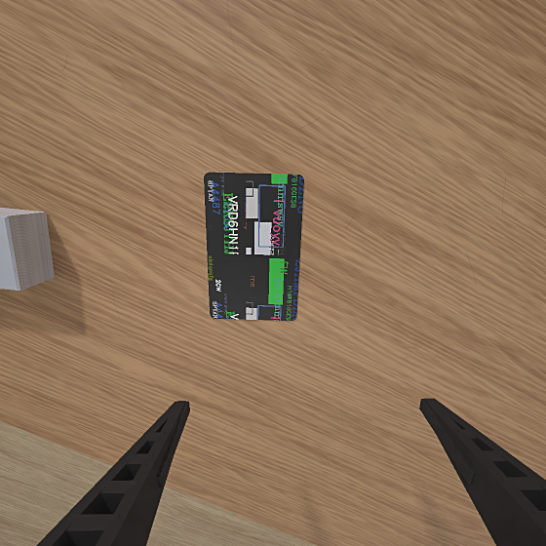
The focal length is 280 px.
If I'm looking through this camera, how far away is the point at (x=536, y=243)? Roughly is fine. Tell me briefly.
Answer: I'd estimate 6 in.
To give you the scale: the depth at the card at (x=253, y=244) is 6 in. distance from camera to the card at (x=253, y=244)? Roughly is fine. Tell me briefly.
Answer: 6 in from the camera.
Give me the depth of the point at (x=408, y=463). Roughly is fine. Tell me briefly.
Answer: The depth is 8 in.
